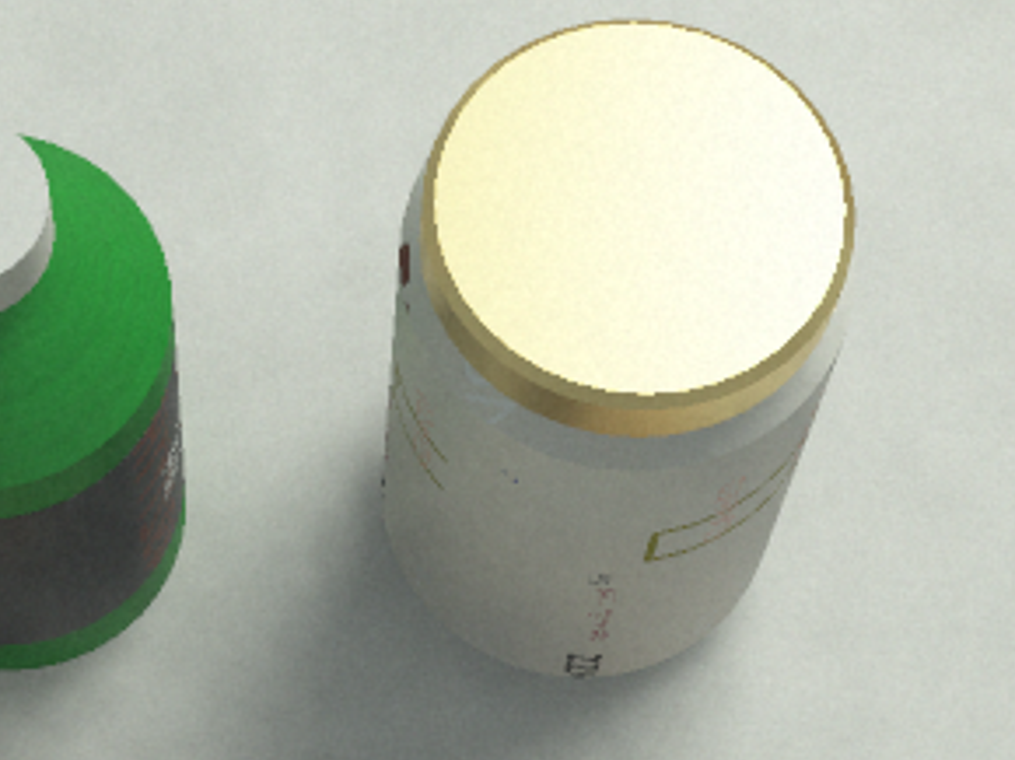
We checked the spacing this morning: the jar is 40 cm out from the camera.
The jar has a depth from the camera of 40 cm.
